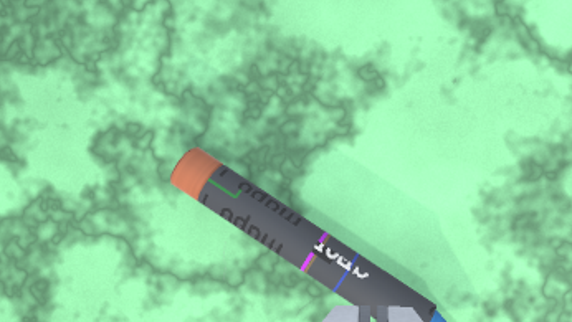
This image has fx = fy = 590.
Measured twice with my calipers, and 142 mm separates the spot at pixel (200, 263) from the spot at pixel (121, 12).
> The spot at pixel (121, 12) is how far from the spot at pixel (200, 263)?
142 mm
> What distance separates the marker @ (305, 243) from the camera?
295 mm
